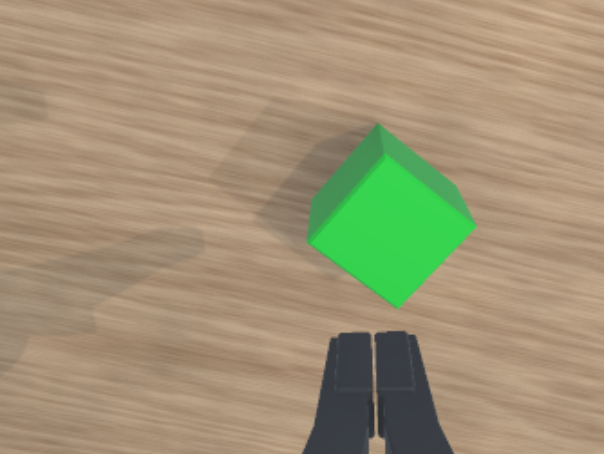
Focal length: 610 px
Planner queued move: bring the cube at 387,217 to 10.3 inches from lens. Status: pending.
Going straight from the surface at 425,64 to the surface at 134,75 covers 5 inches.
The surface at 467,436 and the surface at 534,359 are 2.3 inches apart.
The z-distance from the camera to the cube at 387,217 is 9.2 inches.
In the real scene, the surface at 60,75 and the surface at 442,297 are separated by 8 inches, point to point.
